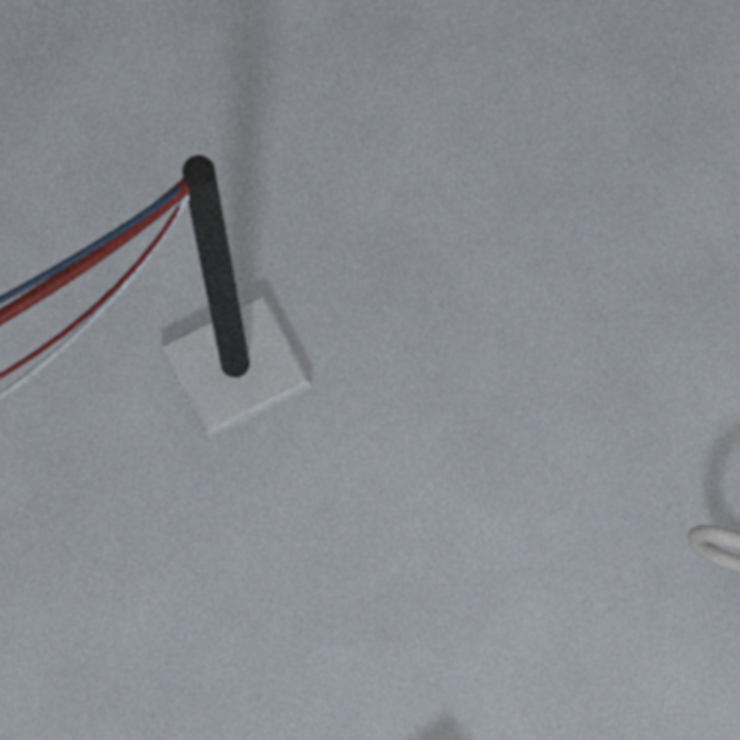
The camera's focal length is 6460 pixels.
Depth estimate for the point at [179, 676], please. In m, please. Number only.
3.7

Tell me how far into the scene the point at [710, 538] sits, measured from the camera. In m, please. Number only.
3.63

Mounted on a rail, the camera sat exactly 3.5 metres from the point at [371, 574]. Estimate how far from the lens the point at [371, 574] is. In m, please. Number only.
3.5

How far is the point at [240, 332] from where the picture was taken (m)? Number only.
3.43

